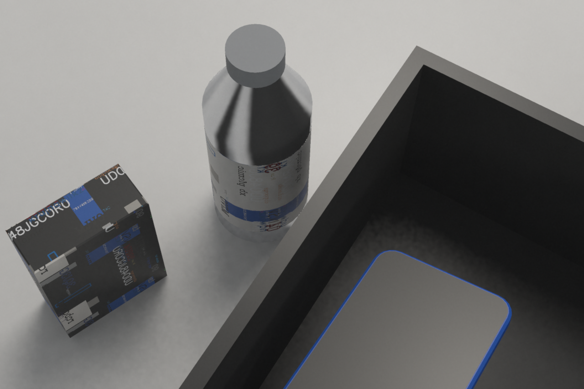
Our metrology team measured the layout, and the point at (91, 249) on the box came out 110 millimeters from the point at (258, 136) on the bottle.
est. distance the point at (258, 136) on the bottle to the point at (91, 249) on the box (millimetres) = 110
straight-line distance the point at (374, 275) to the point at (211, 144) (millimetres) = 119
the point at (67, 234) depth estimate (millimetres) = 512
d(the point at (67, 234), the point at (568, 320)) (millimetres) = 309
